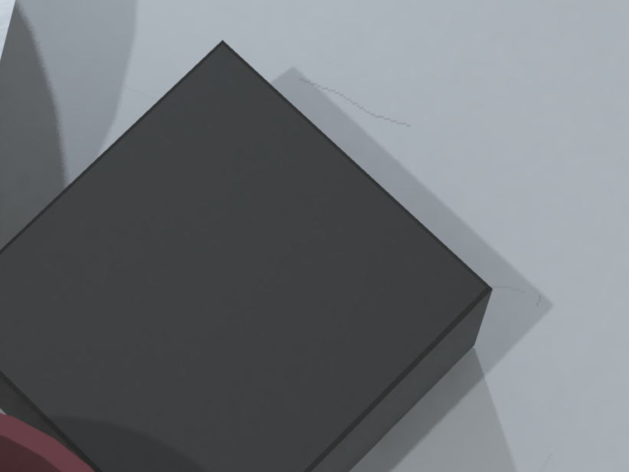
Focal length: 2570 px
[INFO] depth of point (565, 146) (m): 0.47
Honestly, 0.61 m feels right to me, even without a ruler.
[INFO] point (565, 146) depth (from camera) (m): 0.47
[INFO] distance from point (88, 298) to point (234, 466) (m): 0.04
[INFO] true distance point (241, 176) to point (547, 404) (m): 0.07
